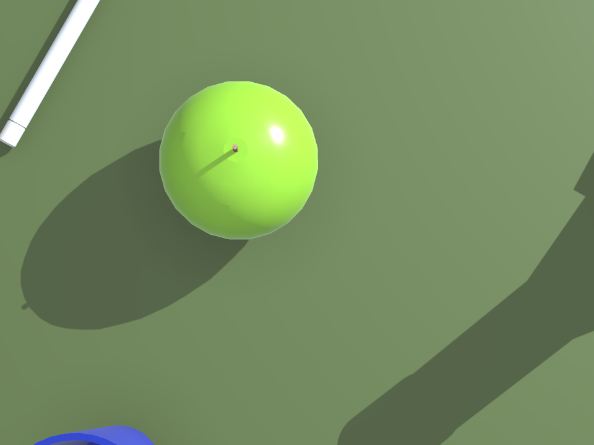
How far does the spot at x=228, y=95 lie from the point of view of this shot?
49 cm.
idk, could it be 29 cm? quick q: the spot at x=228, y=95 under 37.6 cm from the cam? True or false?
False.
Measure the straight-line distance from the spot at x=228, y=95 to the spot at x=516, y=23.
17.8 cm.
